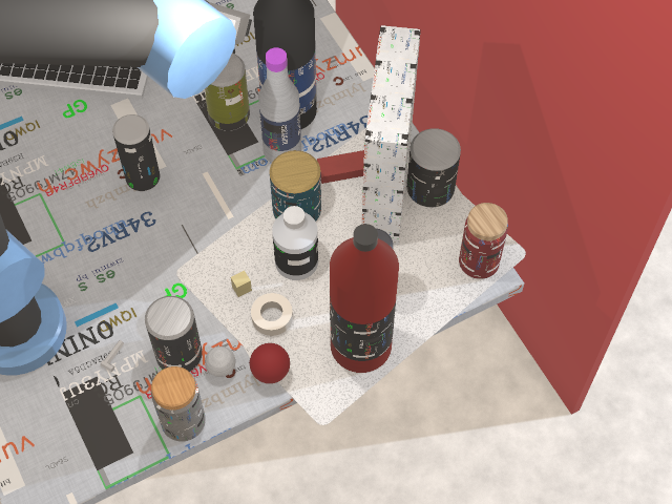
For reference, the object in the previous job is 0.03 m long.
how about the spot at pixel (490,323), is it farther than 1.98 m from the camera Yes
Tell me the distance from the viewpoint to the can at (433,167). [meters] Approx. 1.76 m
